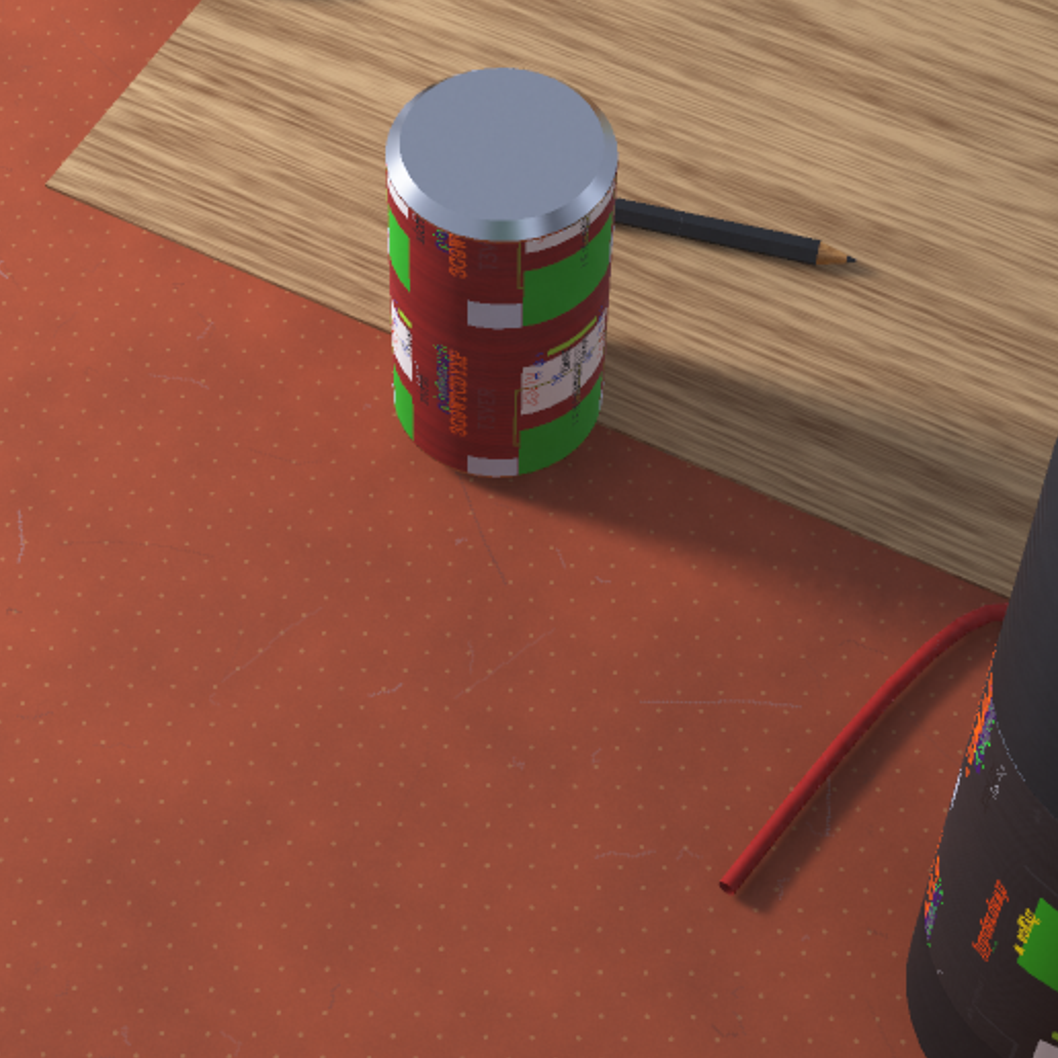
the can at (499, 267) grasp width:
2.5 inches.
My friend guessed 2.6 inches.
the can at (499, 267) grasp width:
2.5 inches.
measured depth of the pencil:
34.4 inches.
